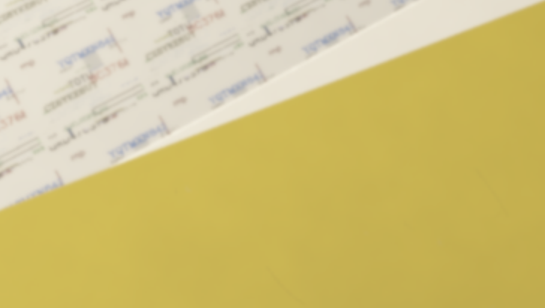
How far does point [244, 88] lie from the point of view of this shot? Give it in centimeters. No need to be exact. 136 cm
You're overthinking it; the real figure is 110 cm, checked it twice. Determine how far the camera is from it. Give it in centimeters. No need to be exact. 110 cm
